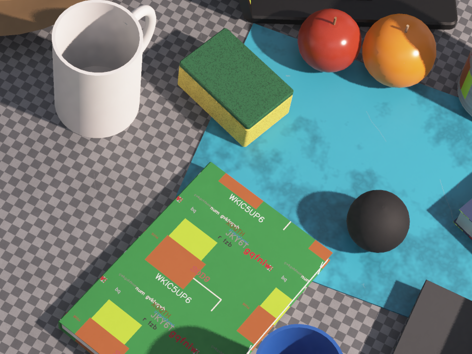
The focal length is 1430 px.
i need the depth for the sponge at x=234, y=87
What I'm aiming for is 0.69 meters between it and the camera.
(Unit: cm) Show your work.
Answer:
Actual size ≈ 10.1 cm
Edge pixels: (195, 49), (274, 124)
Size in the image = √((274 - 195)² + (124 - 49)²) = 109 px
Depth = focal length · actual size / size in the image = 1430 · 10.1 / 109 = 132.5 cm
